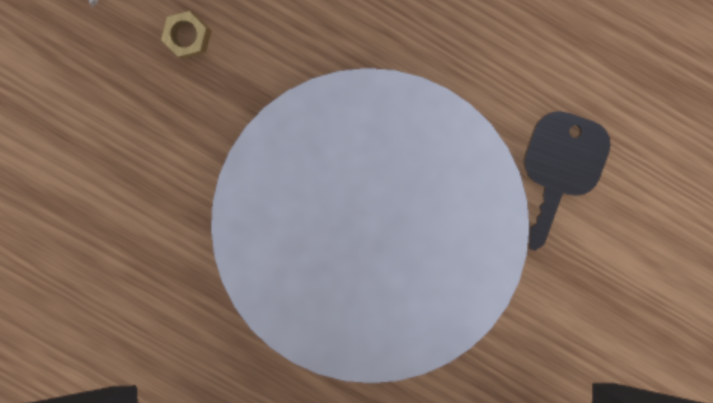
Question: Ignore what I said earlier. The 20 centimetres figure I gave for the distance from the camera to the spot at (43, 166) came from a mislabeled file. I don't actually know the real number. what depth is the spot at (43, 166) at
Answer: Close to 23.1 centimetres.

